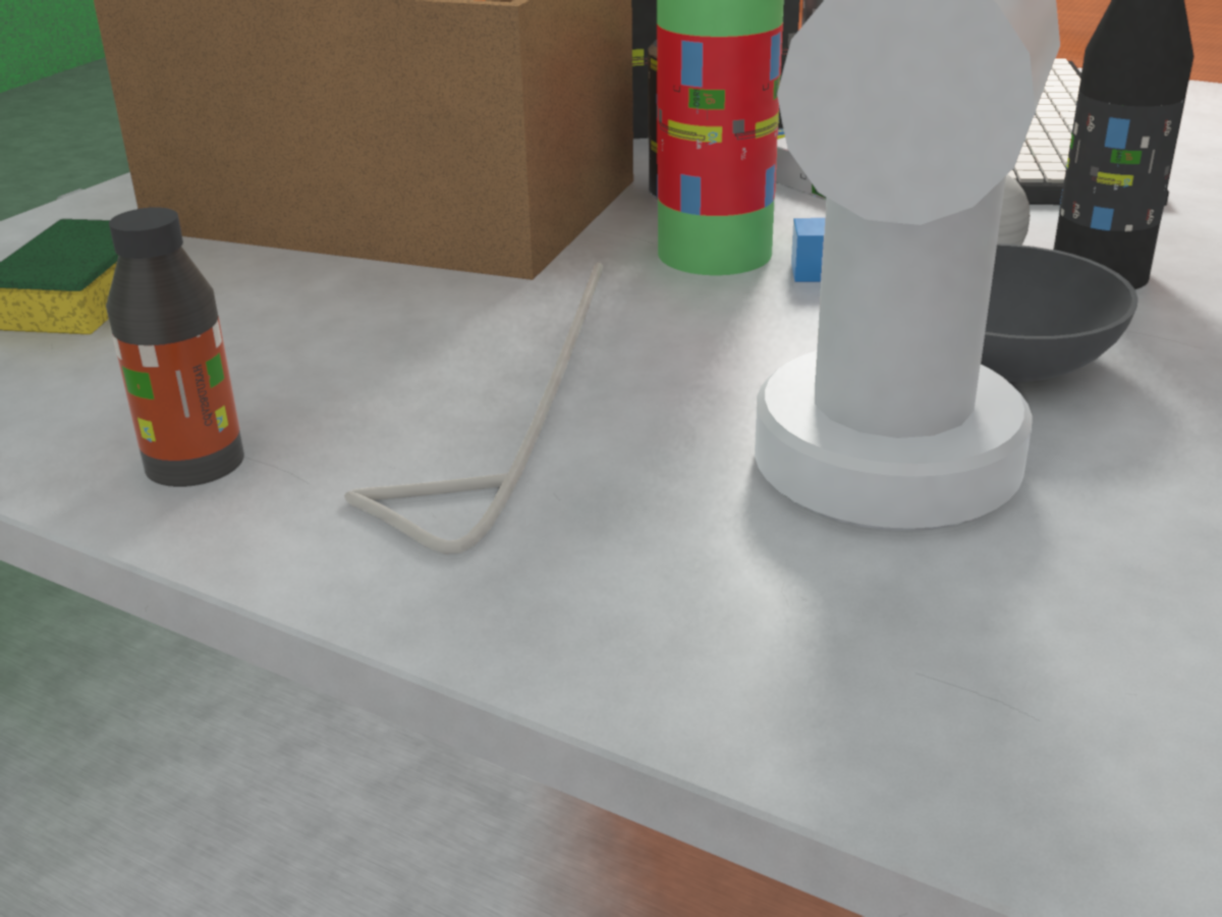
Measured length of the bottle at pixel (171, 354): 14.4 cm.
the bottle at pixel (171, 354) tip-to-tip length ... 14.4 cm
